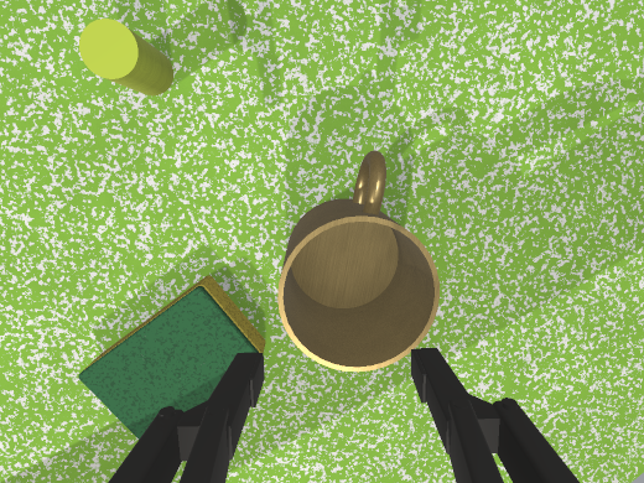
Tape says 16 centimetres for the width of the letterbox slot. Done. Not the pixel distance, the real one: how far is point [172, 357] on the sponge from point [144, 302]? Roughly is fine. ~5 centimetres
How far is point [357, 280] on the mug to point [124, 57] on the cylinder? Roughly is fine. ~21 centimetres
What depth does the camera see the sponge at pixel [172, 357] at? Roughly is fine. ~30 centimetres
